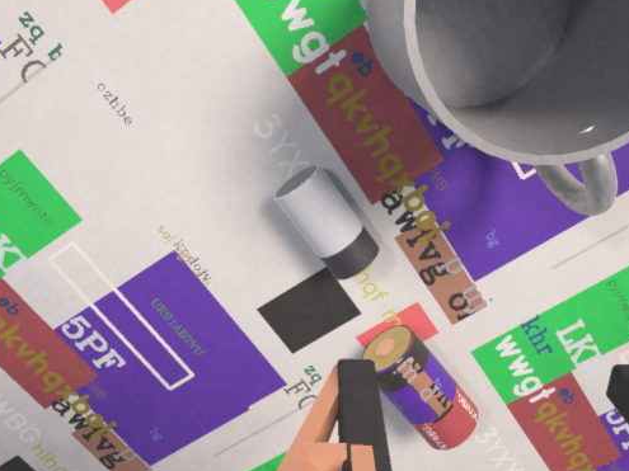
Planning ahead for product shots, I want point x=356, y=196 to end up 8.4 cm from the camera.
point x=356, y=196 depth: 26.7 cm.
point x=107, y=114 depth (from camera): 25.1 cm.
